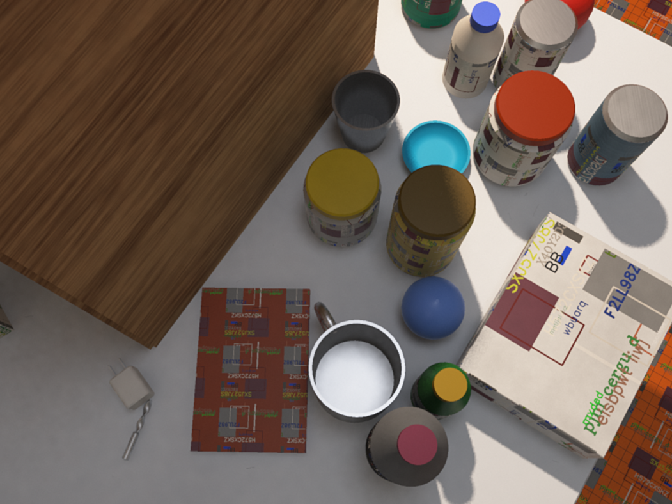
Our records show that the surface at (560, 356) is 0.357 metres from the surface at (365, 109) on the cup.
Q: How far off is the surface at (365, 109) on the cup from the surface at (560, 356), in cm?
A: 35.7 centimeters.
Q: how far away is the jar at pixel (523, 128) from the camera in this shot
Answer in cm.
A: 69.8 centimeters.
